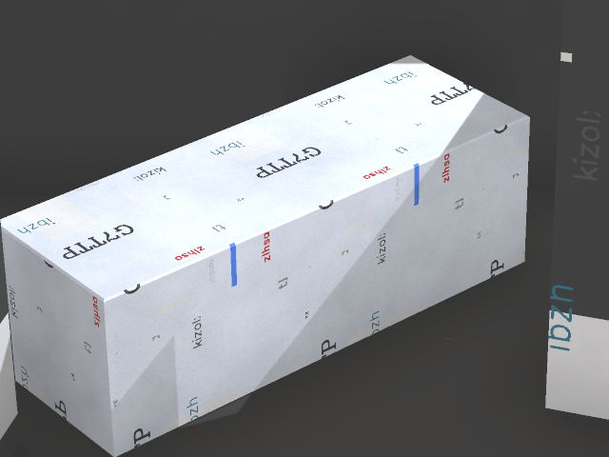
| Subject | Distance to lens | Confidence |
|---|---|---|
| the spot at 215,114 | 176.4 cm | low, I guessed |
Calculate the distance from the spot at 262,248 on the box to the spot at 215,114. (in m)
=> About 0.149 m.
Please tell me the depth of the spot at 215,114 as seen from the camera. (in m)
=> About 1.027 m.
